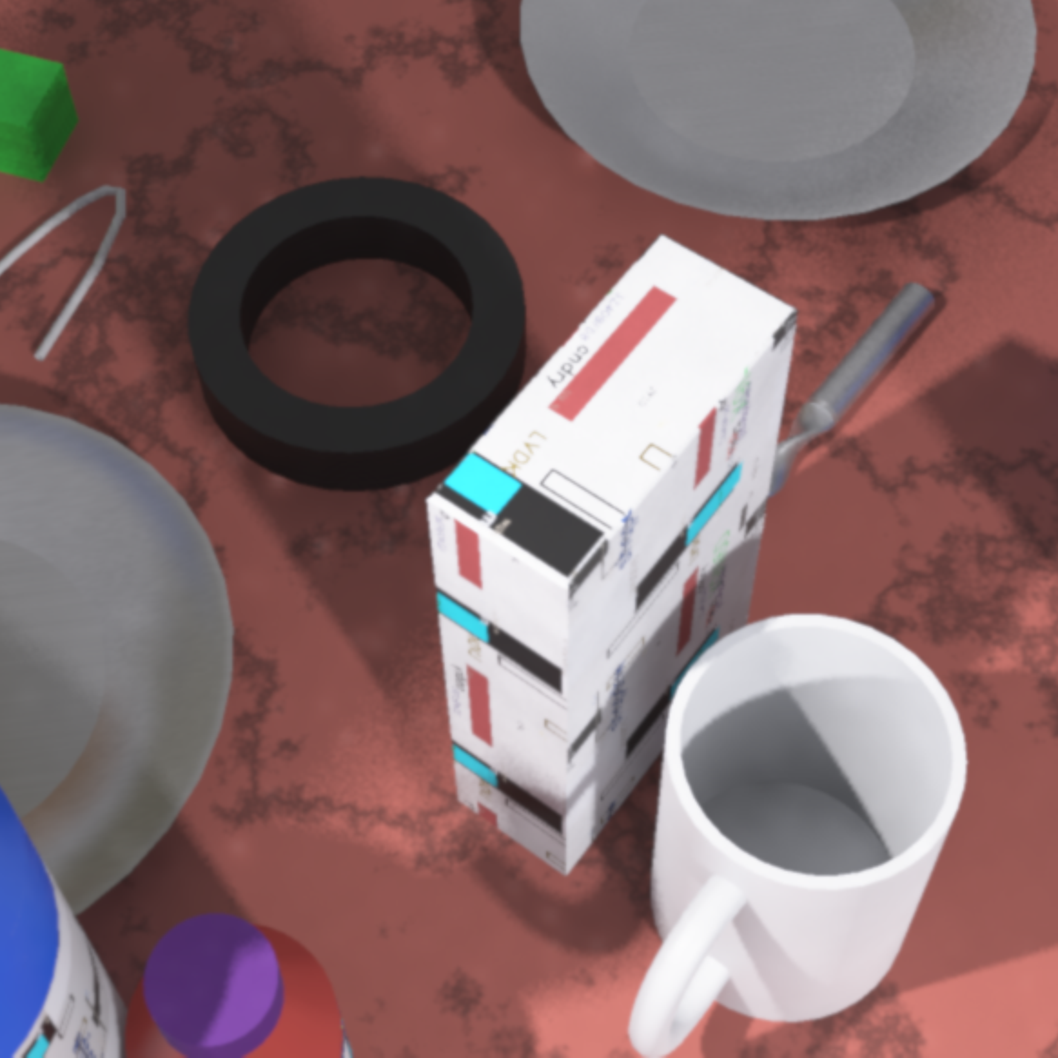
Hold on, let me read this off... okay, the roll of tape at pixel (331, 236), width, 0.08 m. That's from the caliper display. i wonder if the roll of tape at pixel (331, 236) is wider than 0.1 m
no
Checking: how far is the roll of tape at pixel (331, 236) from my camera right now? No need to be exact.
0.53 m
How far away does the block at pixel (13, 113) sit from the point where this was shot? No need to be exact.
0.54 m
